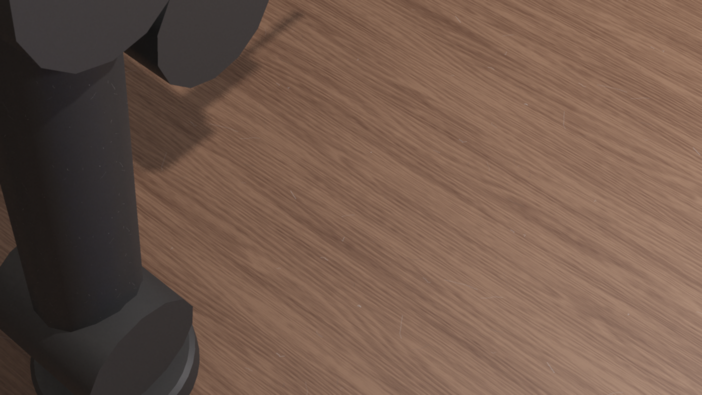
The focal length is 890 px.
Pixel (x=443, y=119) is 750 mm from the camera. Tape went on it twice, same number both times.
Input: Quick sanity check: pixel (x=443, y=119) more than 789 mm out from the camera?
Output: no
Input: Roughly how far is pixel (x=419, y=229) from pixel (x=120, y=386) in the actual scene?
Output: 264 mm
